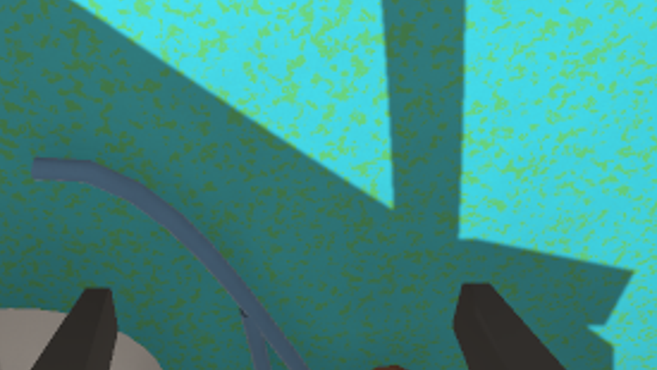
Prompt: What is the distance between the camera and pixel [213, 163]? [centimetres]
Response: About 13.3 centimeters.

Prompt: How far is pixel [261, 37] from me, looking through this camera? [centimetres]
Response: About 11.2 centimeters.

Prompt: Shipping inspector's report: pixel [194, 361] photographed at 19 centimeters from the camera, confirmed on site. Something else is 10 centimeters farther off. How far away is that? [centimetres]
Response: 29 centimeters.

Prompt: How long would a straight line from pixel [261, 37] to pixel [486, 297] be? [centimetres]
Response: About 8.4 centimeters.

